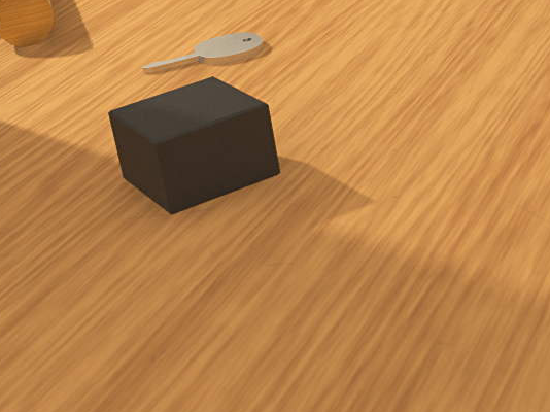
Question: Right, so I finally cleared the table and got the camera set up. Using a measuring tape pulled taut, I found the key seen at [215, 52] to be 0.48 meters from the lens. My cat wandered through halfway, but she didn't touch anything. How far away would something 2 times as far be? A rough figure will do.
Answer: 0.96 meters.

